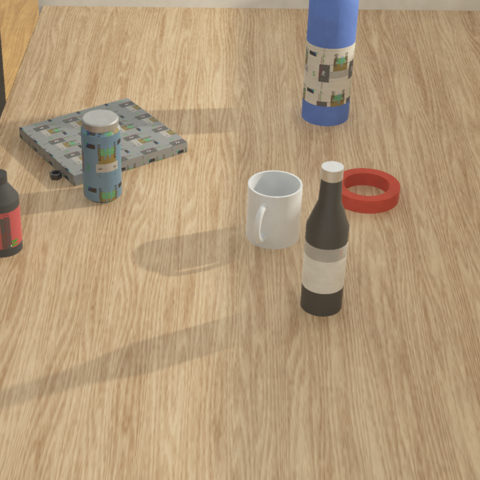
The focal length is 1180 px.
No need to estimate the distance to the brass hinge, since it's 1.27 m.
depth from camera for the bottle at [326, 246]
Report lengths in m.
approx. 1.64 m

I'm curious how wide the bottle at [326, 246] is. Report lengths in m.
approx. 0.06 m

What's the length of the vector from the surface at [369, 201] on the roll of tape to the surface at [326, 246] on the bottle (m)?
approx. 0.32 m

